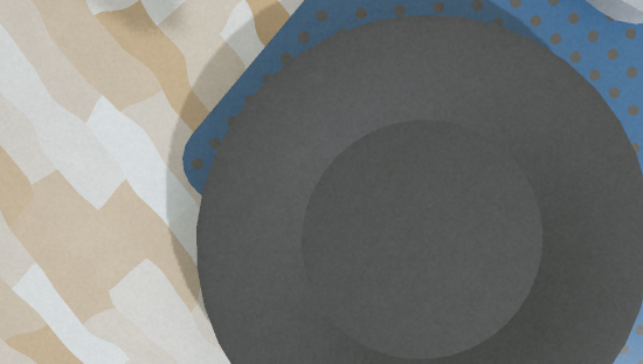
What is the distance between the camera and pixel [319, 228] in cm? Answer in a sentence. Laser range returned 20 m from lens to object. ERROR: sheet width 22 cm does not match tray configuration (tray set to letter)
That 20 m doesn't fit this picture. I'd estimate 20.4 cm.
